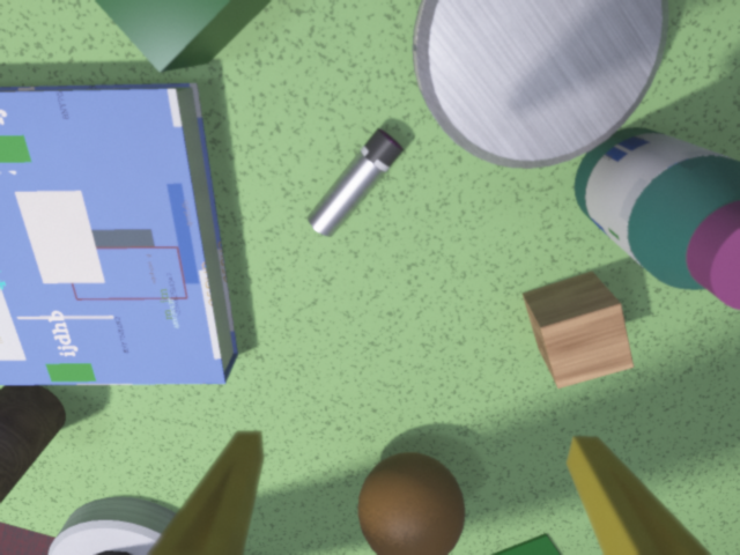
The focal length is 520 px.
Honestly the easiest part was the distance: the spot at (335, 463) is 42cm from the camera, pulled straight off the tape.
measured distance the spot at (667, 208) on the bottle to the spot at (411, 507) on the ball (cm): 24.3
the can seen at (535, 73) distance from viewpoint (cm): 24.9
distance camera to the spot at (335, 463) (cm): 42
